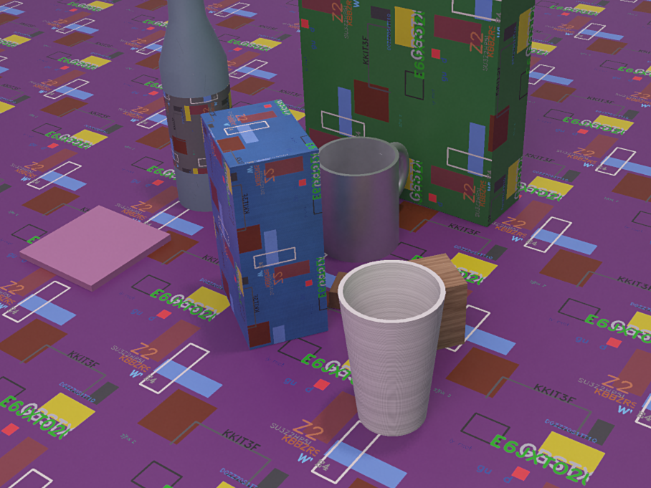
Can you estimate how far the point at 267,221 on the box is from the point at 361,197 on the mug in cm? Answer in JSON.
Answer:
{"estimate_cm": 13.3}
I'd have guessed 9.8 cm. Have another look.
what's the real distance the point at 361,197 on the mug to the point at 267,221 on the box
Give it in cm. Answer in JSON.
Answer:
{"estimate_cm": 13.3}
